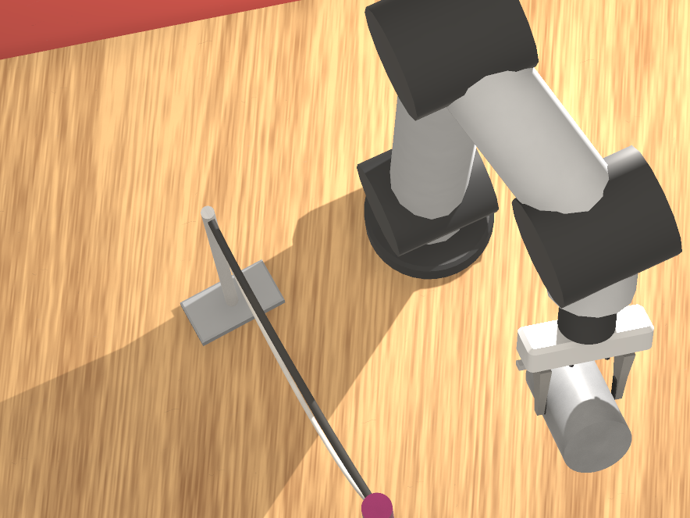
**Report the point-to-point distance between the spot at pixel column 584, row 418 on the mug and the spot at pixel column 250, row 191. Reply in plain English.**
A straight line from the spot at pixel column 584, row 418 on the mug to the spot at pixel column 250, row 191 would be 0.64 meters long.

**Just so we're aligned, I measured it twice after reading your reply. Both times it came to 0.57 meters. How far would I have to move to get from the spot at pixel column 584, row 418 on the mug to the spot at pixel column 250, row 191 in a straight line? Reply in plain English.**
The straight-line distance between the spot at pixel column 584, row 418 on the mug and the spot at pixel column 250, row 191 is 0.57 meters.

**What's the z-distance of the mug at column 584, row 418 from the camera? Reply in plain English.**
The depth of the mug at column 584, row 418 is 2.46 meters.

